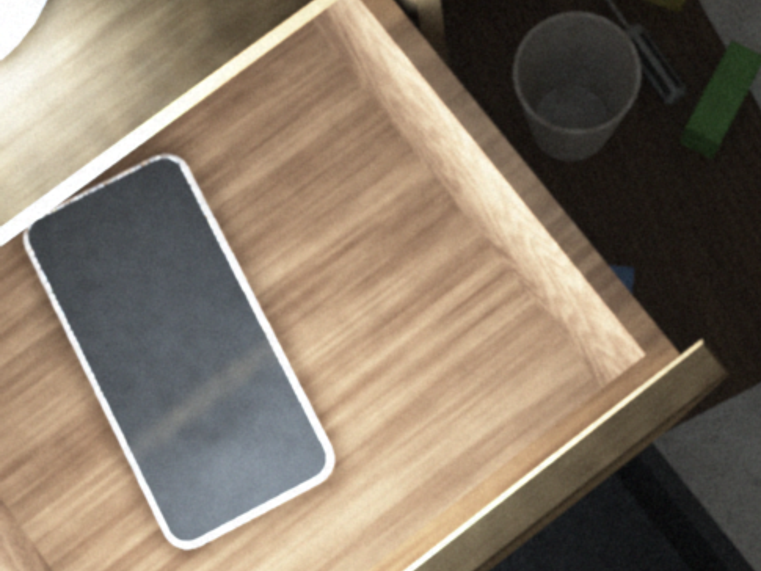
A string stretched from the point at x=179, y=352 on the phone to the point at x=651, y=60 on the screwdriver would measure 61.4 cm.
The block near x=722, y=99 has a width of 2.8 cm.
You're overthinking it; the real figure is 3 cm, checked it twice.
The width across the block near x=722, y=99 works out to 3 cm.
